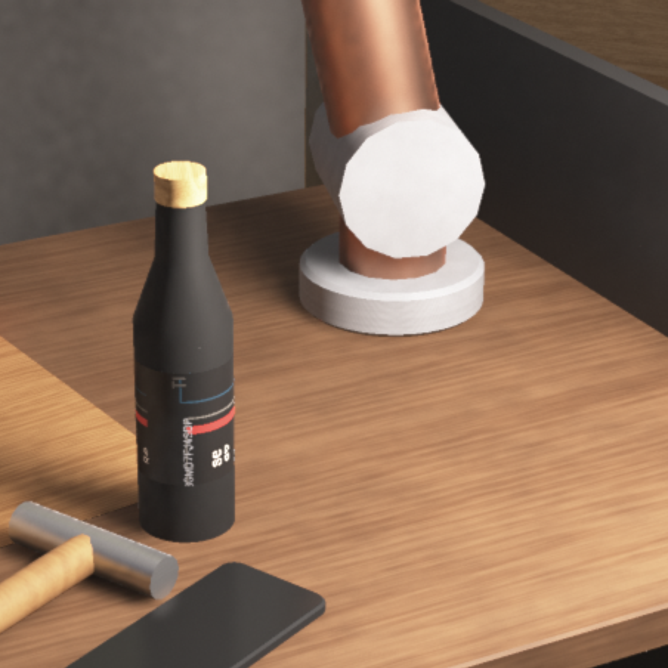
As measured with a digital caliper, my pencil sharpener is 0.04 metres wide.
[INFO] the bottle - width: 0.06 metres
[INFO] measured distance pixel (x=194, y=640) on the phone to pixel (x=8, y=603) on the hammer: 0.11 metres
